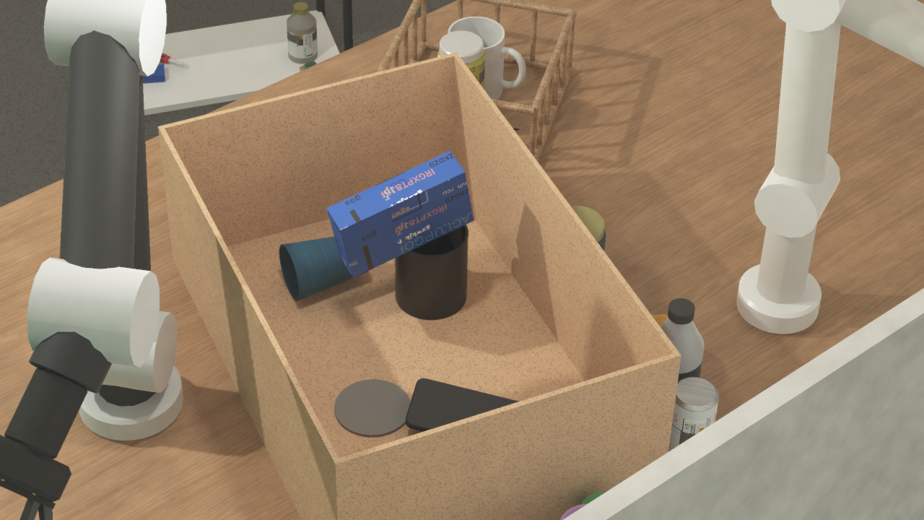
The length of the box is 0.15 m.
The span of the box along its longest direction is 0.15 m.
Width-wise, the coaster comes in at 0.08 m.
